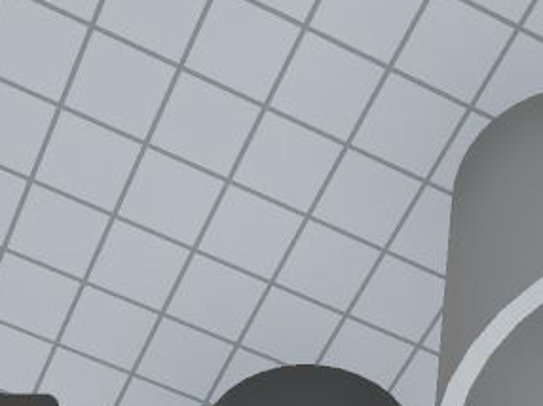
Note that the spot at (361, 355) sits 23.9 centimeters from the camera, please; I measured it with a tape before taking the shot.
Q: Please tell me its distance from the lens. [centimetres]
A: It's 23.9 centimeters.
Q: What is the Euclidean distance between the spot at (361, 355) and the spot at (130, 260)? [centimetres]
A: It comes to 6.5 centimeters.
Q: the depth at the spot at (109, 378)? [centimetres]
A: 24.8 centimeters from the camera.
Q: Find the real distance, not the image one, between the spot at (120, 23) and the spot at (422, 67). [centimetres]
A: It comes to 6.8 centimeters.
